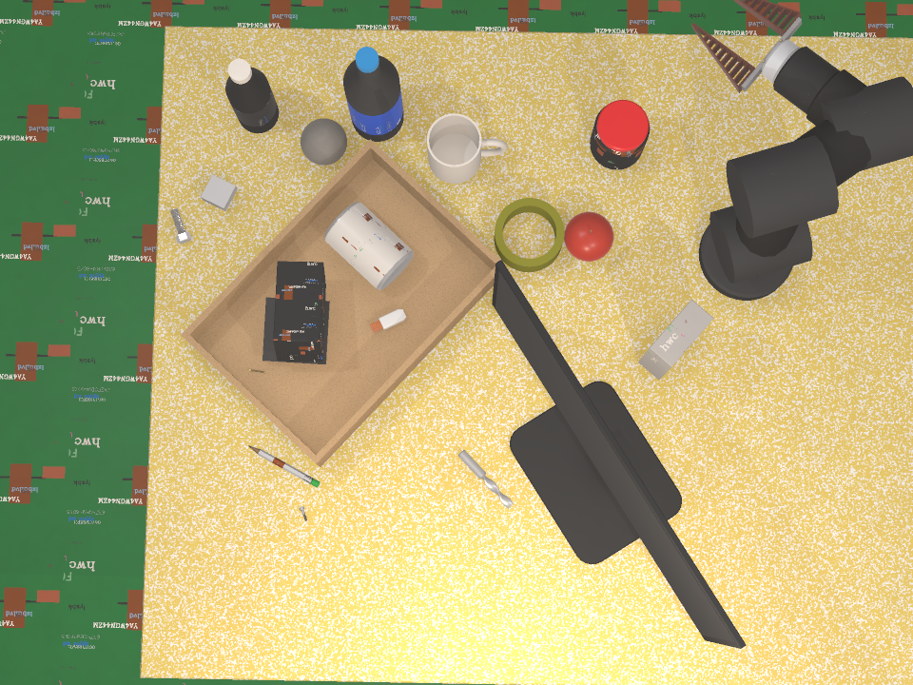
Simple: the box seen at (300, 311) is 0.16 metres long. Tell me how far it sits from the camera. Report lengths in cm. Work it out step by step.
True size ≈ 16.0 cm (your figure)
Edge pixels: (297, 360), (301, 262)
Size in pixels = √((301 - 297)² + (360 - 262)²) = 98 px
Focal length ≈ 1880 px
Distance = focal length · true size / size in pixels = 1880 · 16.0 / 98 = 306.9 cm
